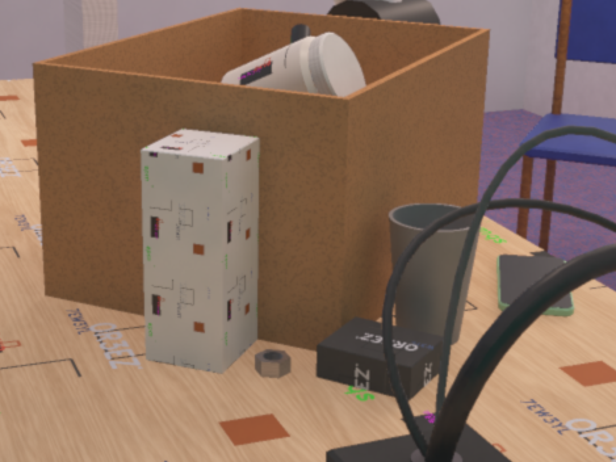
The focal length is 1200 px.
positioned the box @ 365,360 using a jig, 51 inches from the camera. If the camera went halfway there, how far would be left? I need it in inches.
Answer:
25.5 inches
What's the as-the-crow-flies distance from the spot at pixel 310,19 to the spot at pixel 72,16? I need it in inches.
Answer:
126.5 inches
